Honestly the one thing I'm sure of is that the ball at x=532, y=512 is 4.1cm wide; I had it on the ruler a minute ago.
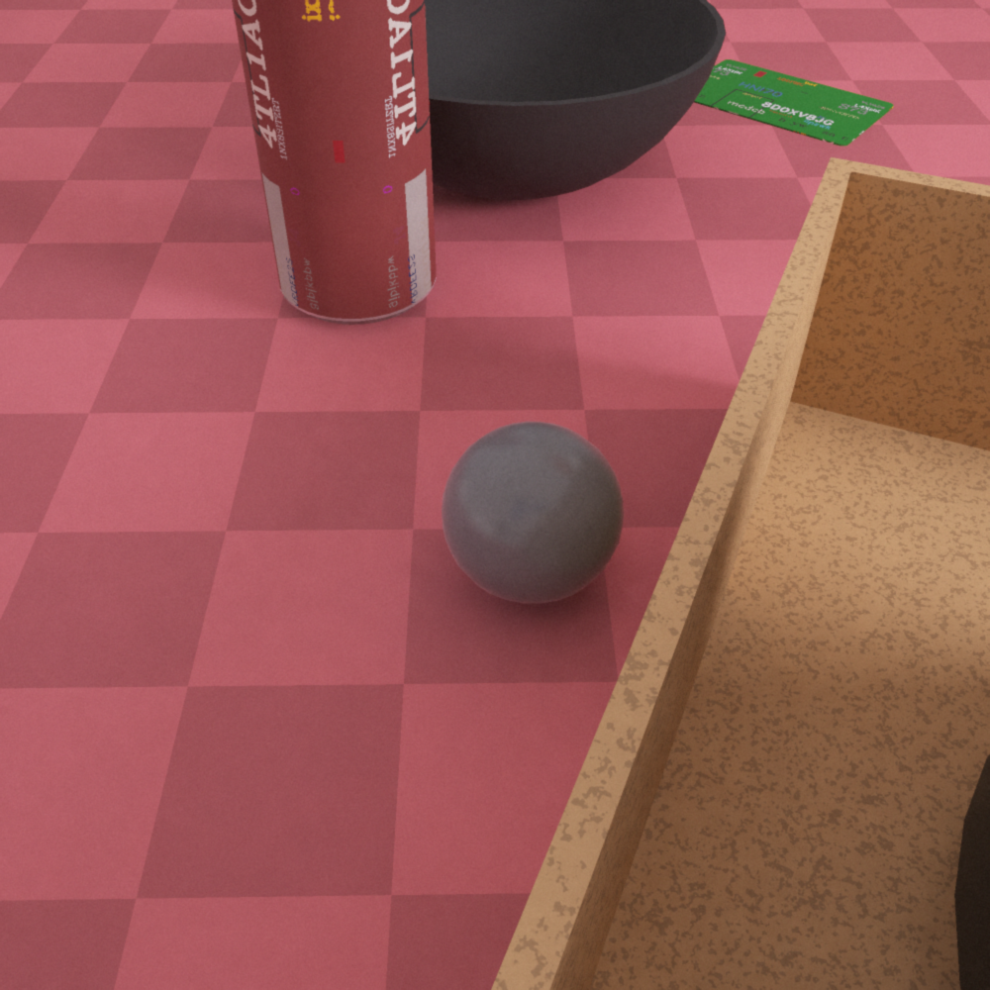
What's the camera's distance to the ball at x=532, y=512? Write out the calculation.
True size = 4.1 cm, as given
Opposite edges: (468, 447), (596, 575)
Size in pixels = sqrt((596 - 468)**2 + (575 - 447)**2) = 181 px
Focal length ~ 1010 px
Depth = focal length * true size / size in pixels = 1010 * 4.1 / 181 = 22.9 cm
